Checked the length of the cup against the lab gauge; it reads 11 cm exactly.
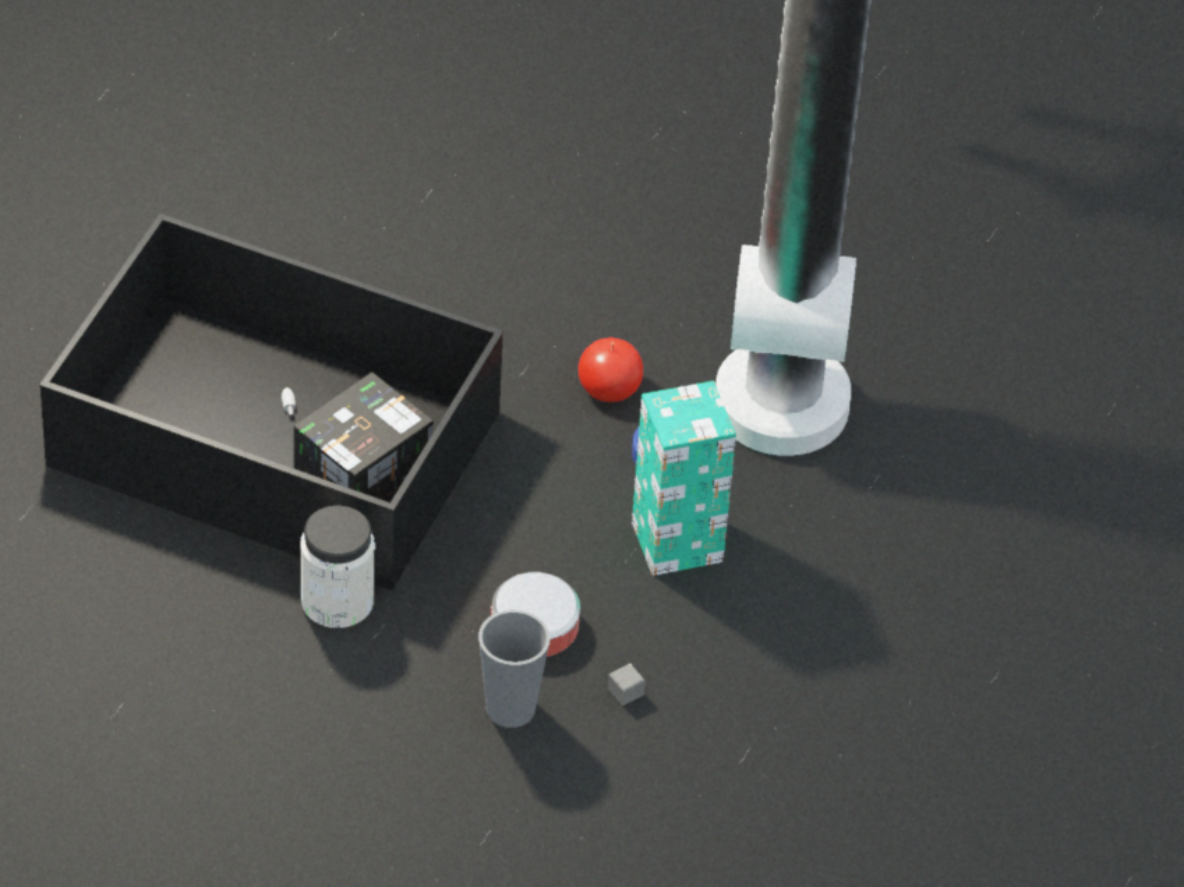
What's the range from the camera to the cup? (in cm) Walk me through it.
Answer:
Actual span ≈ 11.0 cm (as stated)
Edges: (513, 610), (513, 727)
Span in the image = 727 - 610 = 117 px
Focal length ≈ 4460 px
Depth = focal length × actual span / span in the image = 4460 × 11.0 / 117 = 419.3 cm
